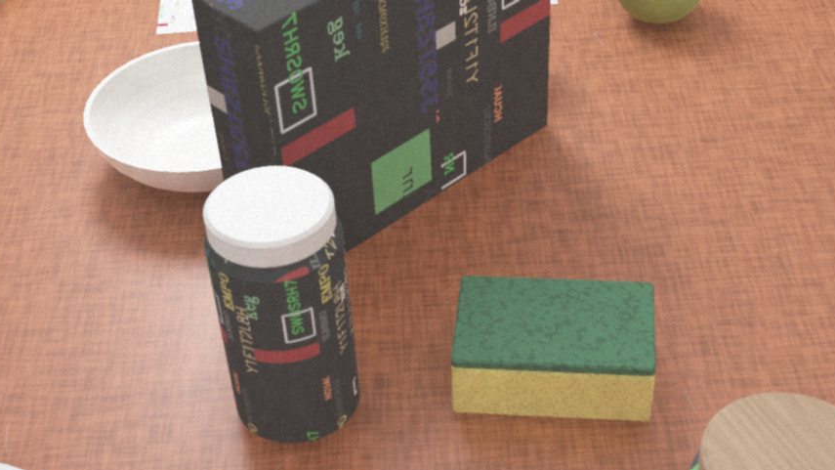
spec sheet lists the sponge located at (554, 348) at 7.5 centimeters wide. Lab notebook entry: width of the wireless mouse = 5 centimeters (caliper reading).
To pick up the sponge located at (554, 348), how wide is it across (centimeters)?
7.5 cm.
